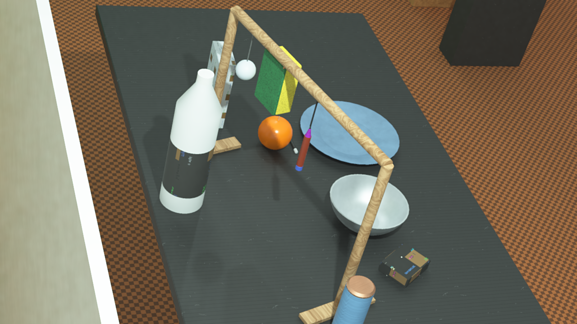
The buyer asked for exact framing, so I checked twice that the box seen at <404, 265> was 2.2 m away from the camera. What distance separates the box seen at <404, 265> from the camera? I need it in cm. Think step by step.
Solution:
Depth ~ 220.0 cm (given)
So the depth is 220.0 cm.
